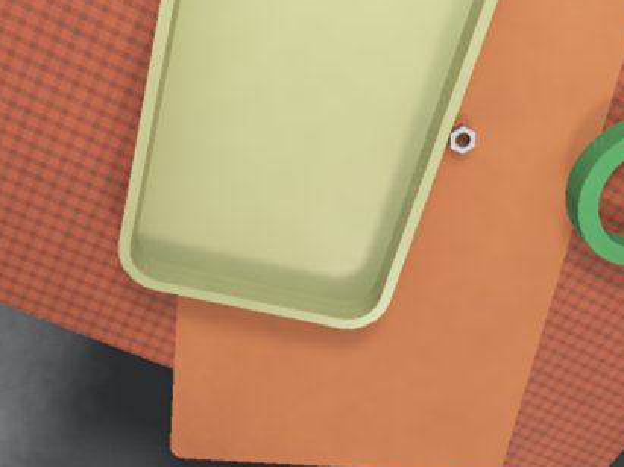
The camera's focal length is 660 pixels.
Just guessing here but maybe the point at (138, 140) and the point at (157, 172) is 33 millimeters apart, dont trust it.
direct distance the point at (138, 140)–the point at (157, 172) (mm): 40
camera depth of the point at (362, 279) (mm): 482
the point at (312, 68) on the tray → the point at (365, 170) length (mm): 77
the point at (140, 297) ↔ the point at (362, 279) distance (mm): 161
